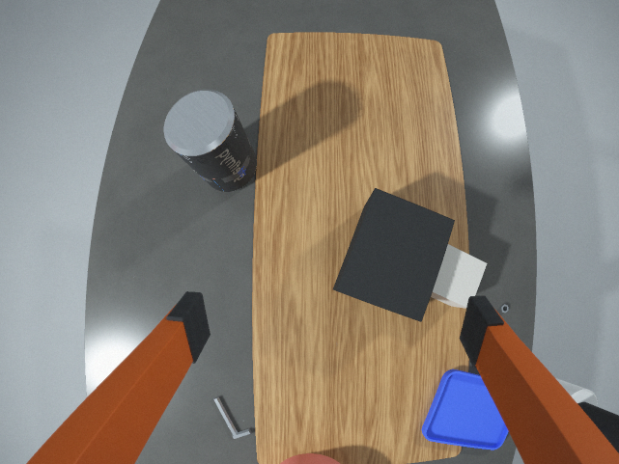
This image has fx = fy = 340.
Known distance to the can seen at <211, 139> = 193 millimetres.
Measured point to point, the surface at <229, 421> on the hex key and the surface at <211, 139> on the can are 223 millimetres apart.
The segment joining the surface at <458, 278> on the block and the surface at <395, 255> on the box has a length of 59 millimetres.
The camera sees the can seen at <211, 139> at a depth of 193 millimetres.
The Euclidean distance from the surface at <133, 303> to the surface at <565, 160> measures 1384 millimetres.
